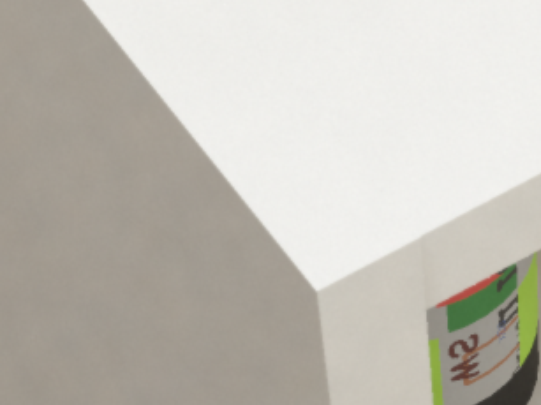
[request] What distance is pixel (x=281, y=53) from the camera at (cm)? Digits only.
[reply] 37.7
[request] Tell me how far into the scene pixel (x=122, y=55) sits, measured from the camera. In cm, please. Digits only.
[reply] 38.1
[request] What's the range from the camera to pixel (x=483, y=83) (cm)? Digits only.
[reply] 37.1
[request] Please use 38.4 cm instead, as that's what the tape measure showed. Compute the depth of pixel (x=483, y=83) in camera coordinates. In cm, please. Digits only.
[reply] 38.4
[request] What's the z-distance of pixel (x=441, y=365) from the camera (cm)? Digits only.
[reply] 54.3
